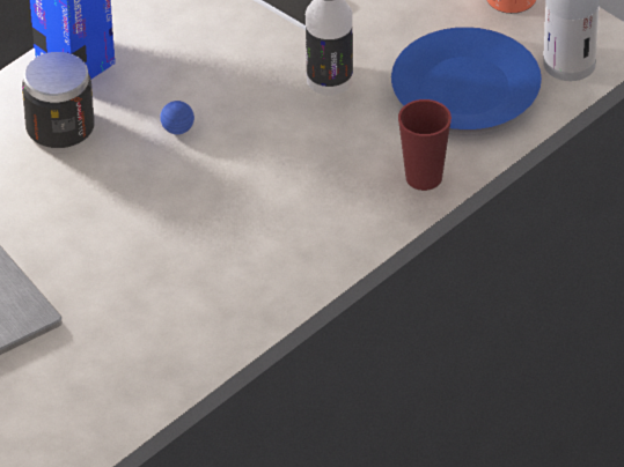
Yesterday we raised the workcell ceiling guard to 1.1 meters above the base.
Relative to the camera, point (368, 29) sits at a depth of 5 meters.
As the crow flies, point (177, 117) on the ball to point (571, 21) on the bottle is 0.5 meters.
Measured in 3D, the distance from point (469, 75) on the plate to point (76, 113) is 0.5 meters.
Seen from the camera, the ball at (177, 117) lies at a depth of 4.8 meters.
